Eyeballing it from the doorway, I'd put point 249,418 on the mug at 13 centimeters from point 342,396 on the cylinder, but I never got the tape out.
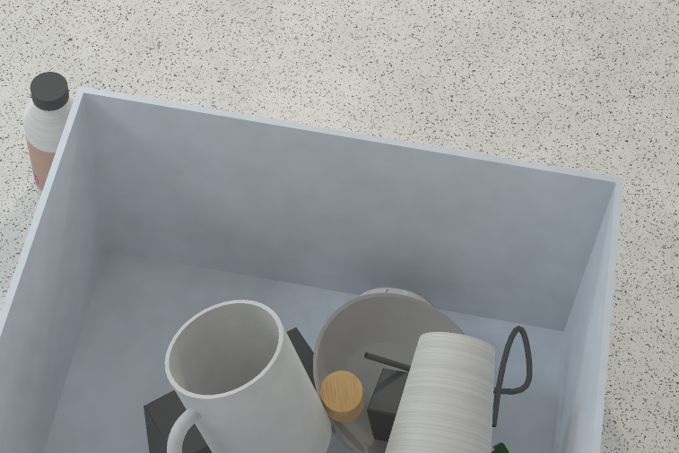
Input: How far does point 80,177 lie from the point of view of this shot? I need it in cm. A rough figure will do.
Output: 115
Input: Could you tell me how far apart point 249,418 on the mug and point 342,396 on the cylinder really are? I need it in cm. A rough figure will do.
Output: 9
